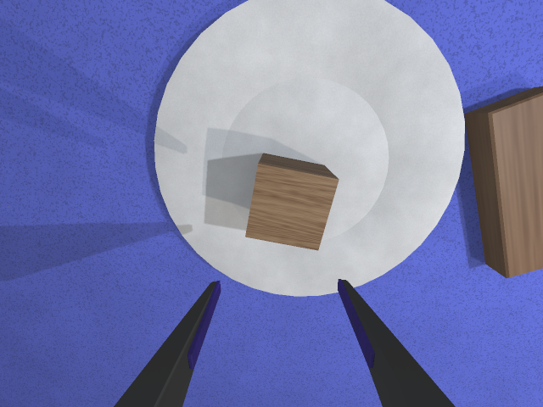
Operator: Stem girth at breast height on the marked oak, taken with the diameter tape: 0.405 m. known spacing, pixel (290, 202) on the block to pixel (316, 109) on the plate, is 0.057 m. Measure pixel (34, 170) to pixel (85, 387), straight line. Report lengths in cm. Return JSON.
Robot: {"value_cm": 19.6}
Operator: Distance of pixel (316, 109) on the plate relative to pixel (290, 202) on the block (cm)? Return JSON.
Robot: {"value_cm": 5.7}
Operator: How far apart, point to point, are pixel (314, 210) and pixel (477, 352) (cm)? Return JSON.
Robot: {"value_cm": 19.6}
